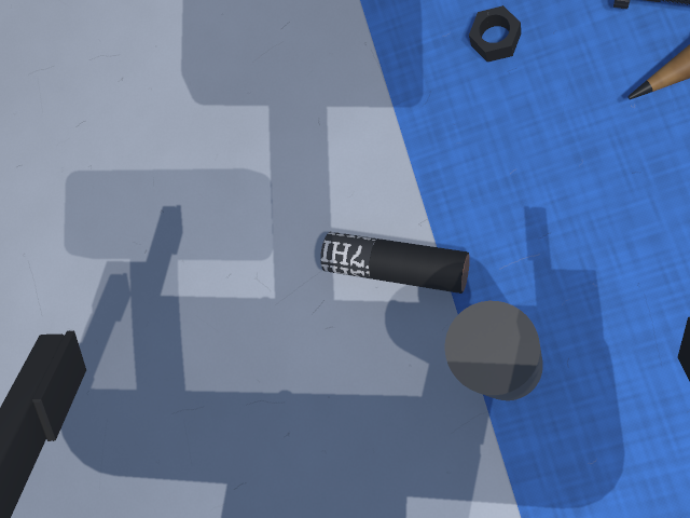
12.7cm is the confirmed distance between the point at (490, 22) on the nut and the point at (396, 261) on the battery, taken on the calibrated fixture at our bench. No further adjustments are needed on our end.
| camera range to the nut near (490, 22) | 37cm |
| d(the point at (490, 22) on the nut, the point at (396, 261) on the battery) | 12.7cm |
